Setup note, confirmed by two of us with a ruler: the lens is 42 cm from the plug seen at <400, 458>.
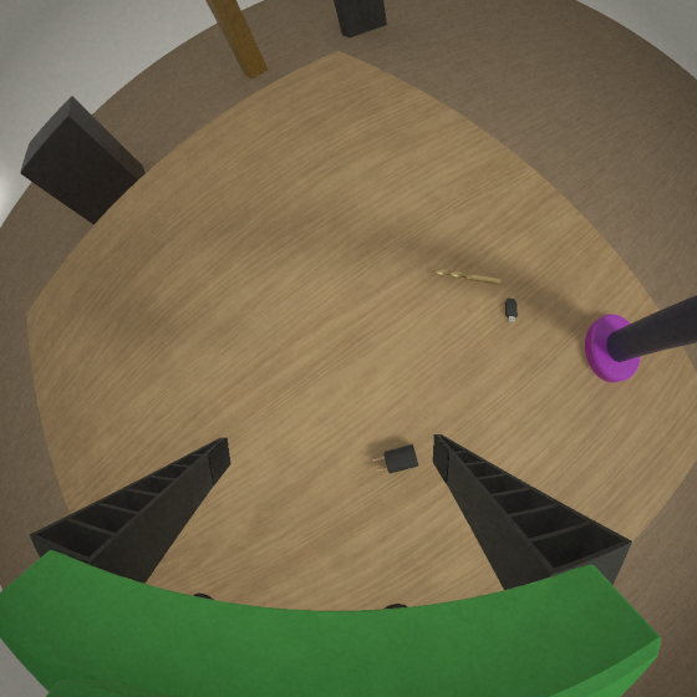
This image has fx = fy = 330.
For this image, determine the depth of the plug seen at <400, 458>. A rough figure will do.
42 cm
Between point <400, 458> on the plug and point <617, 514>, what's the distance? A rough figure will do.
40 cm
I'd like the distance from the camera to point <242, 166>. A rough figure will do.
63 cm
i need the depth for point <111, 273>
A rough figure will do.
65 cm
